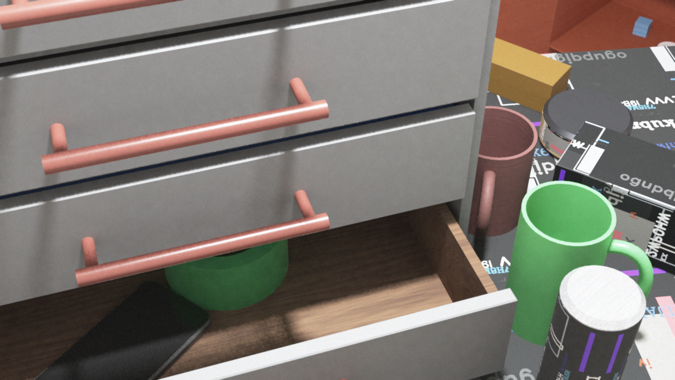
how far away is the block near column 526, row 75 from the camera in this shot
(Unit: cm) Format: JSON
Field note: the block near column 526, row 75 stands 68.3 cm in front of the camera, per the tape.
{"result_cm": 68.3}
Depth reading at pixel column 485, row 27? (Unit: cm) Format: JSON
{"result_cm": 43.1}
